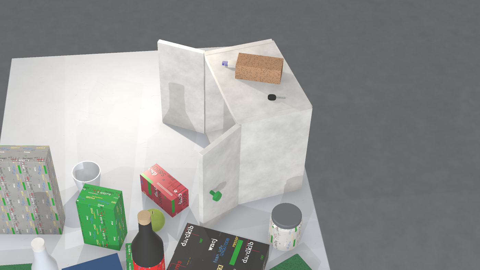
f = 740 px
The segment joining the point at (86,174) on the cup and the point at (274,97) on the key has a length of 0.59m.
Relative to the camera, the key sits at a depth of 1.91m.
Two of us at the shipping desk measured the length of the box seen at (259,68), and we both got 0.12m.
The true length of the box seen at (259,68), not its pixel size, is 0.12m.
